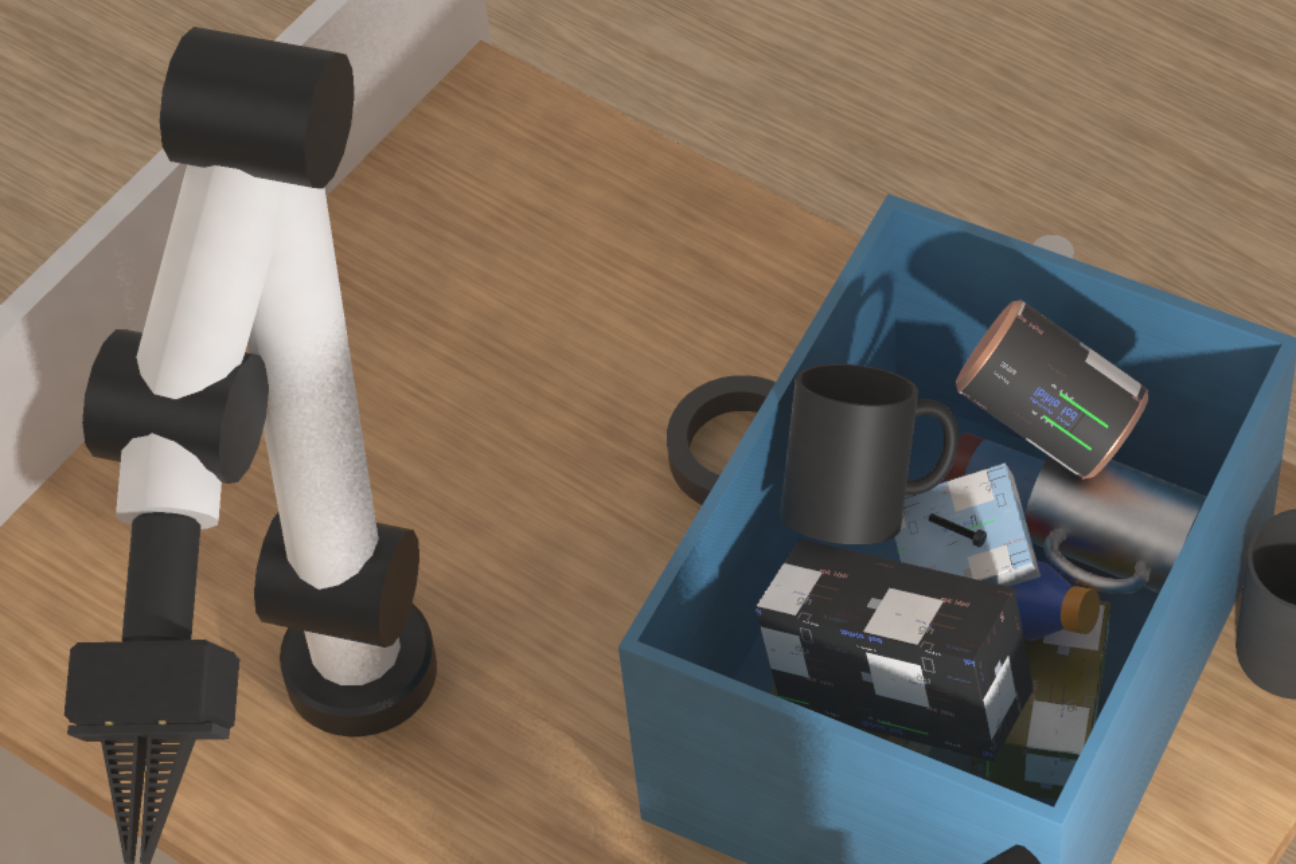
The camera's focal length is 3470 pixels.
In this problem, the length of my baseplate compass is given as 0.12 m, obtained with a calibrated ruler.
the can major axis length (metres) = 0.11
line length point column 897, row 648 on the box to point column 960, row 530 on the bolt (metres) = 0.12
